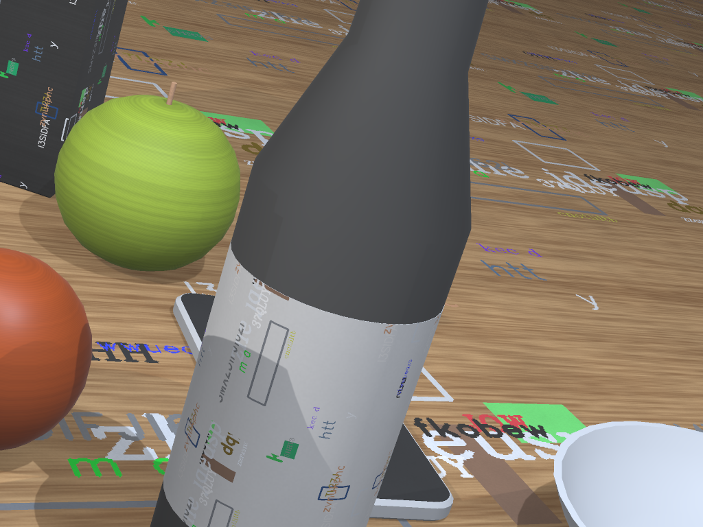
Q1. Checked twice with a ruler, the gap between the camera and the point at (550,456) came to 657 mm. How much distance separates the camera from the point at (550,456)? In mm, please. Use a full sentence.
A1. The distance between the lens and the point at (550,456) is 657 mm.

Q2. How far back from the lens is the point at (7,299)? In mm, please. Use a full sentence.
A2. The point at (7,299) has a depth from the camera of 476 mm.

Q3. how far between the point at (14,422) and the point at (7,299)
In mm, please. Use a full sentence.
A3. The 3D distance between the point at (14,422) and the point at (7,299) comes to 46 mm.

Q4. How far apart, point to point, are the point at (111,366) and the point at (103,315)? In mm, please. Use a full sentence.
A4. The 3D distance between the point at (111,366) and the point at (103,315) comes to 52 mm.

